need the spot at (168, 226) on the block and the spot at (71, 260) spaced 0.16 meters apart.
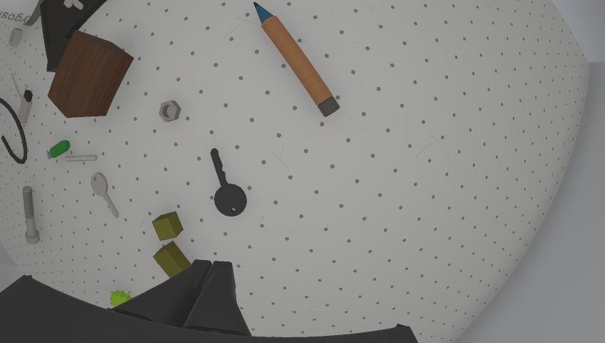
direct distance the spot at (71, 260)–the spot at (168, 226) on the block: 0.21 meters.
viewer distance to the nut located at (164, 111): 0.18 meters.
